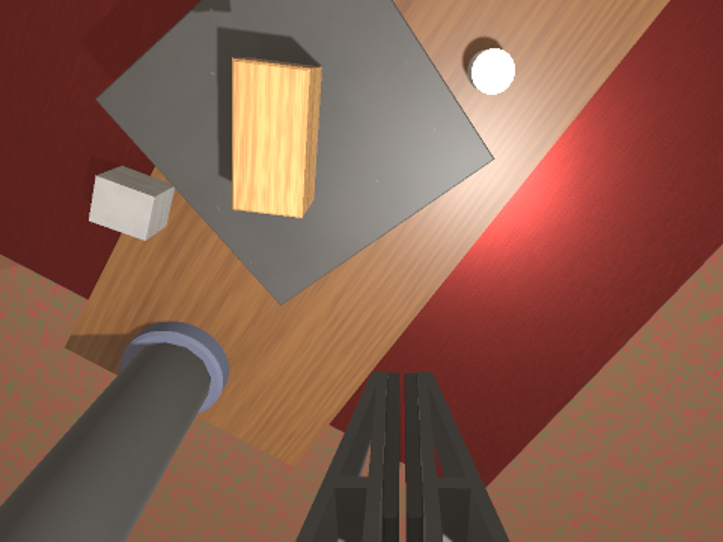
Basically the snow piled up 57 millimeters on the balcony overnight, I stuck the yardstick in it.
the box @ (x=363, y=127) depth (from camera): 281 millimeters.
